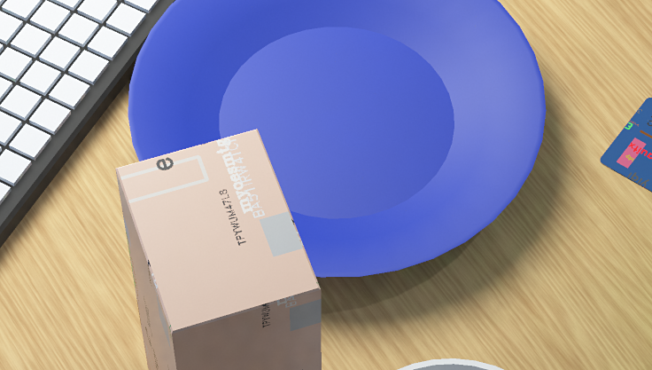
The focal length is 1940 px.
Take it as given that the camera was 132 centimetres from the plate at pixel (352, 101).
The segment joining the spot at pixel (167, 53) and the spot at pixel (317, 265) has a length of 20 centimetres.
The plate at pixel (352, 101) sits 132 centimetres from the camera.
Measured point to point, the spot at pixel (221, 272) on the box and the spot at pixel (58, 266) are 29 centimetres apart.
